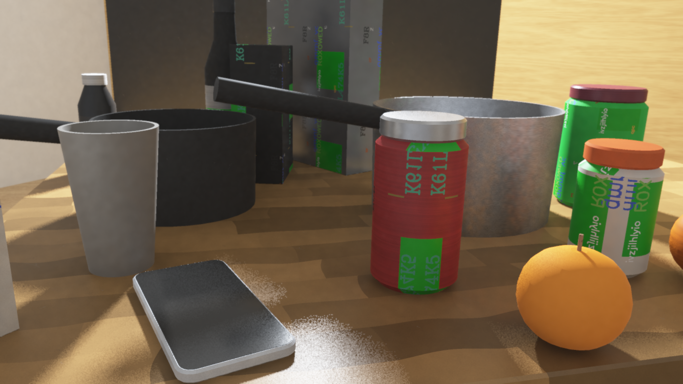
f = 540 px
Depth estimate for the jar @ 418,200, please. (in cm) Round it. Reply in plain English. 37 cm, roughly.
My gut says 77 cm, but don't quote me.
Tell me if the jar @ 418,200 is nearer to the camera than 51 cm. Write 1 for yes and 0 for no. 1
